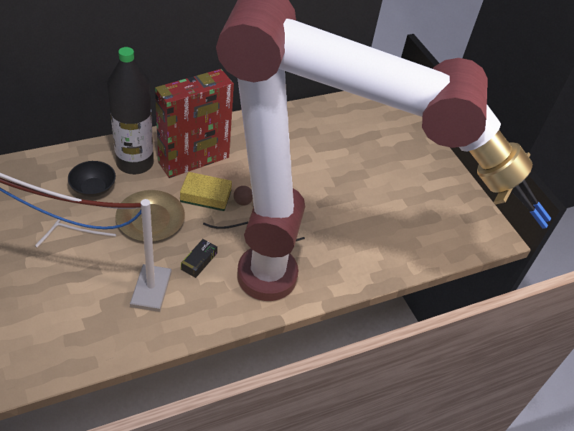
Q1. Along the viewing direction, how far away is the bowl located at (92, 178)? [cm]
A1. 155.8 centimetres

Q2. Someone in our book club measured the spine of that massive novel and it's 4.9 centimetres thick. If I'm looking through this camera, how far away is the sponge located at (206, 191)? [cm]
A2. 152.7 centimetres

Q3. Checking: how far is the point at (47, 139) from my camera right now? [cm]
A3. 184 centimetres

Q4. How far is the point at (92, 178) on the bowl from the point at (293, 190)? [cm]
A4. 53 centimetres

